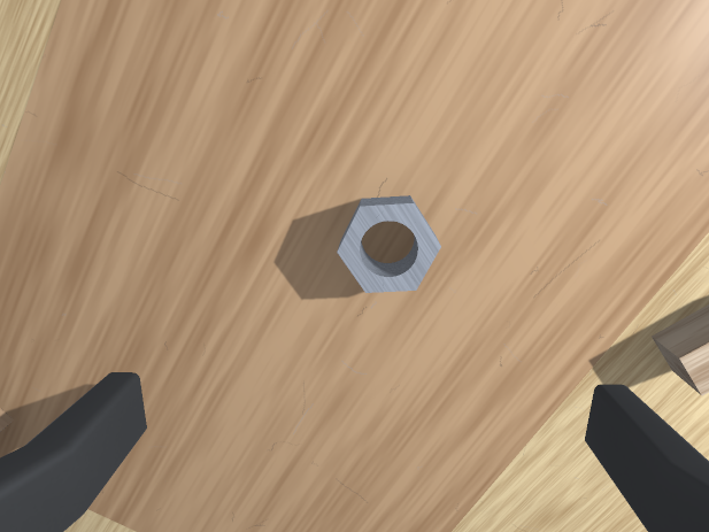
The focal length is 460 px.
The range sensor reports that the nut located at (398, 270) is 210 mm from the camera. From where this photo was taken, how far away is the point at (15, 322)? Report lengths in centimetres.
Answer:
approx. 24.3 cm
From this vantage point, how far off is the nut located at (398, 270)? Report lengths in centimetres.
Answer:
21 cm
